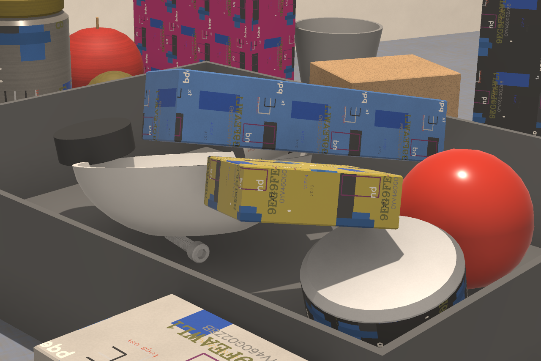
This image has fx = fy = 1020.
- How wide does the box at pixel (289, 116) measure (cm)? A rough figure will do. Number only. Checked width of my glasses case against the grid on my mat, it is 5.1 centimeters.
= 4
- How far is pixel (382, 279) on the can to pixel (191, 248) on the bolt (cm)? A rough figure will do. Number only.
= 15
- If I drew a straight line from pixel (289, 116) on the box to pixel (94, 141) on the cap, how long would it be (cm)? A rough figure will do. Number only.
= 14
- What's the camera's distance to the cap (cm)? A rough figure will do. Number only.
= 65
